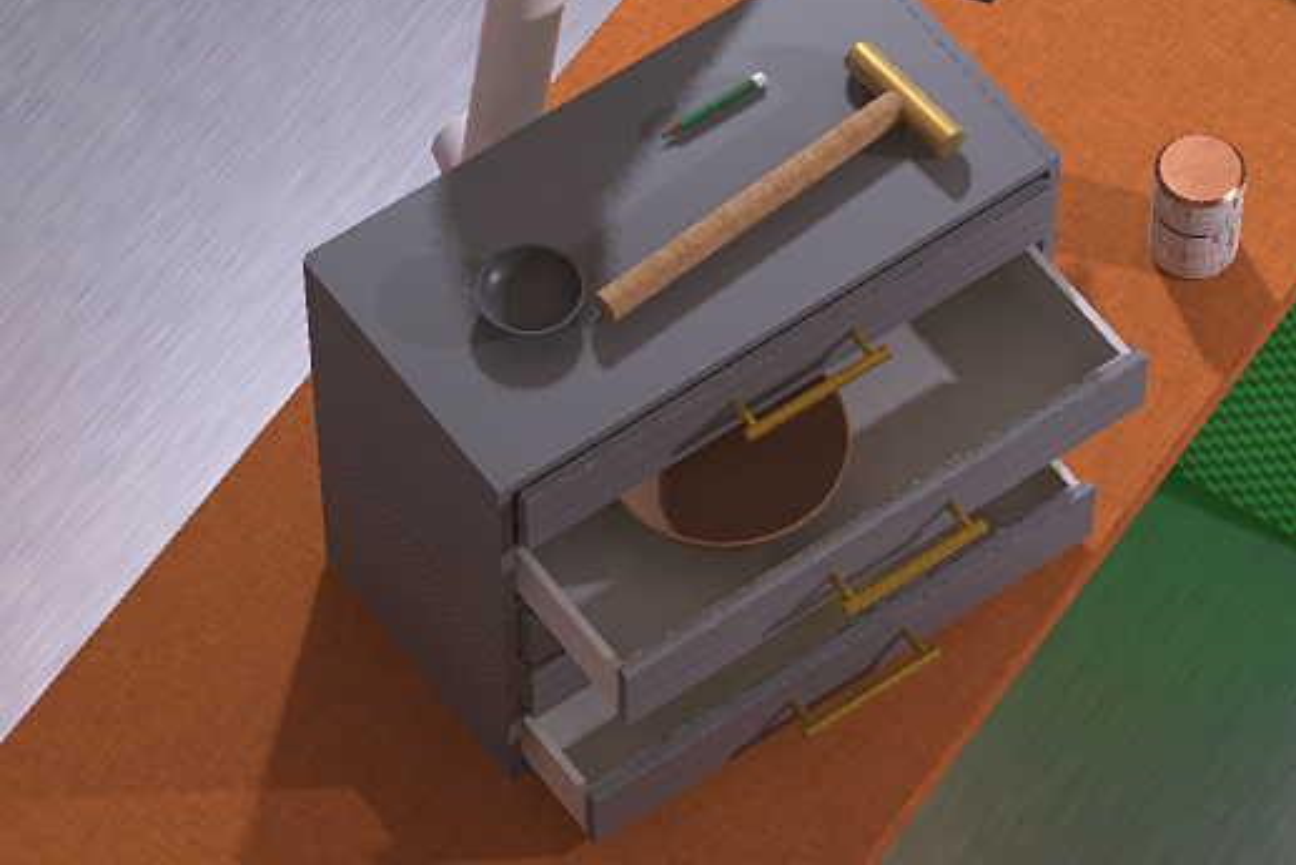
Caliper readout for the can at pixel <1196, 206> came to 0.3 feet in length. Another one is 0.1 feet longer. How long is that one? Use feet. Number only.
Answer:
0.4
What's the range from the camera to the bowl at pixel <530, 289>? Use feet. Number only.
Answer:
12.8
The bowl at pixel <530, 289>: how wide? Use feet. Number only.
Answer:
0.2
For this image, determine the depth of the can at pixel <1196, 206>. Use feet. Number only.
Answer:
13.9
